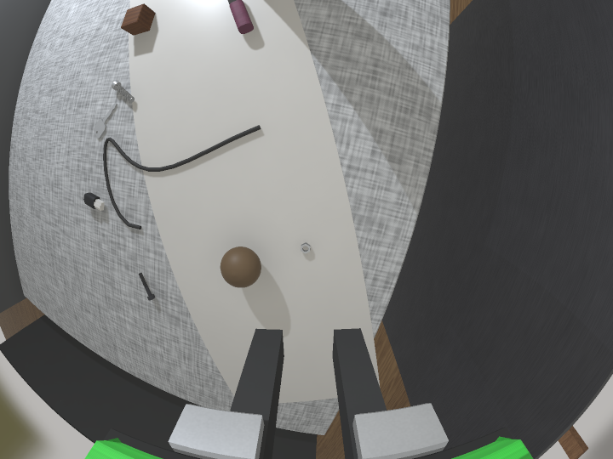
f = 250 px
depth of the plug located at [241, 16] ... 19 cm
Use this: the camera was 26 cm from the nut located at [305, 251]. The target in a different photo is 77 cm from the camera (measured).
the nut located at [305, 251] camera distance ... 26 cm
